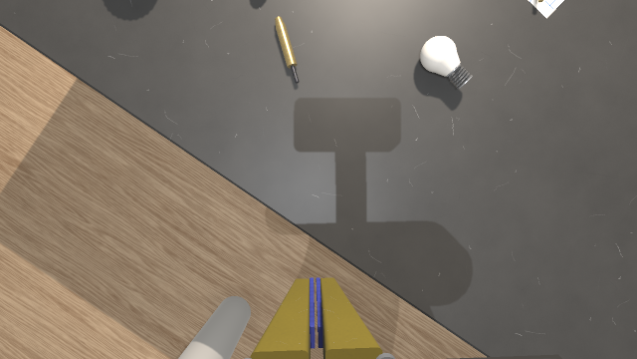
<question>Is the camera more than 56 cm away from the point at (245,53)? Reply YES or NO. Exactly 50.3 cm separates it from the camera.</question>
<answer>NO</answer>
